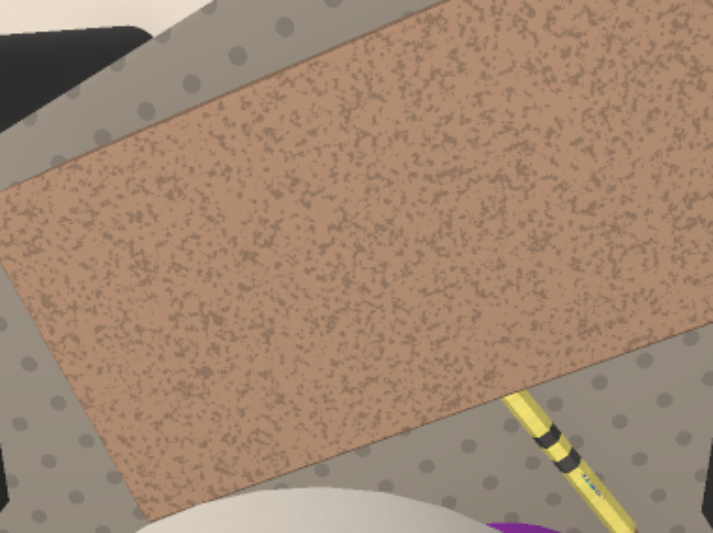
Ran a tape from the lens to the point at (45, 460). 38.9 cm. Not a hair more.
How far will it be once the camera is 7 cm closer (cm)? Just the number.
31.9

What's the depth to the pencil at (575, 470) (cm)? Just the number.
36.7

